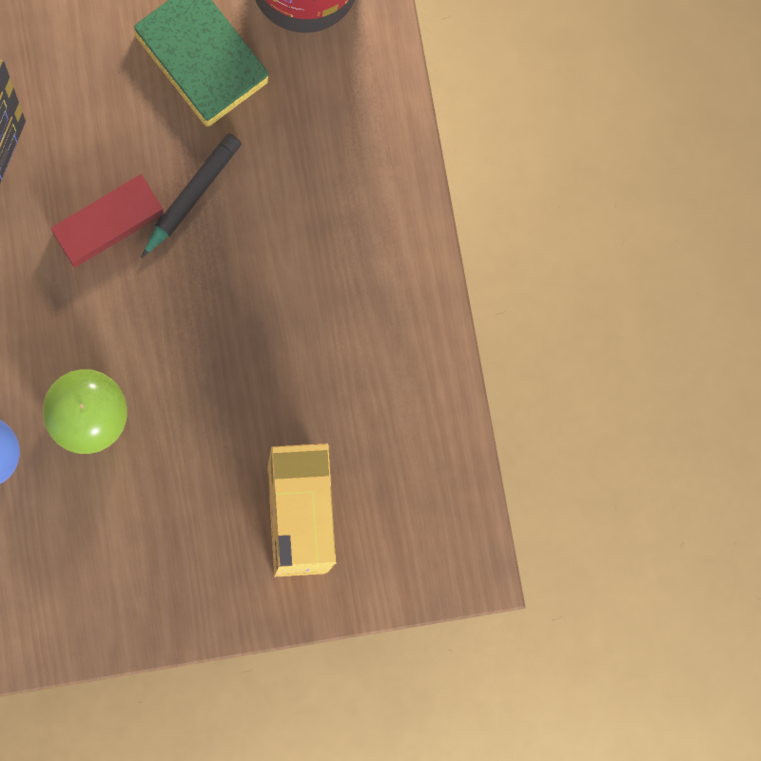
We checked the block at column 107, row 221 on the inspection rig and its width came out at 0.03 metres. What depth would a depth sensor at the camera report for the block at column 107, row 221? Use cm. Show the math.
Actual size: about 3.0 cm (as stated)
Edges: (95, 200), (119, 240)
Size in pixels = sqrt((119 - 95)^2 + (240 - 200)^2) = 47 px
Focal length: about 2310 px
Depth = focal length * actual size / size in pixels = 2310 * 3.0 / 47 = 147.4 cm
